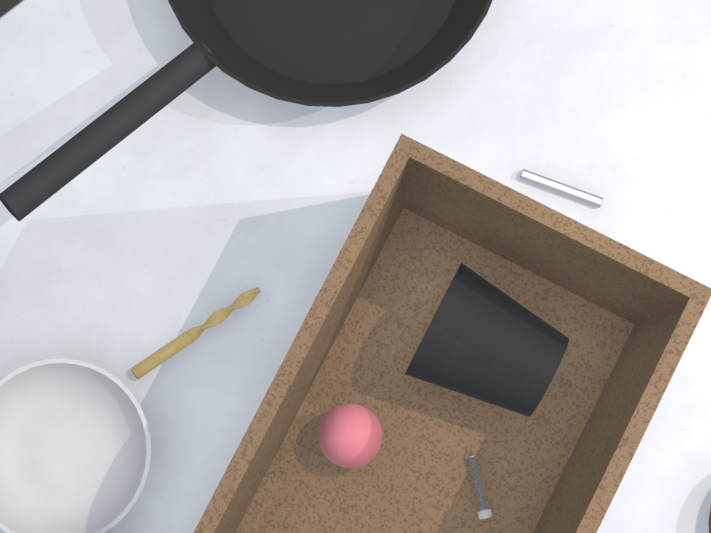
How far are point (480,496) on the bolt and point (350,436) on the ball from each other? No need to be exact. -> 10 cm
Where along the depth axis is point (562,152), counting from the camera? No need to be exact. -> 96 cm
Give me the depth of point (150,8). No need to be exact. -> 98 cm
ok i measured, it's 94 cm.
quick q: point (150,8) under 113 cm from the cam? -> yep
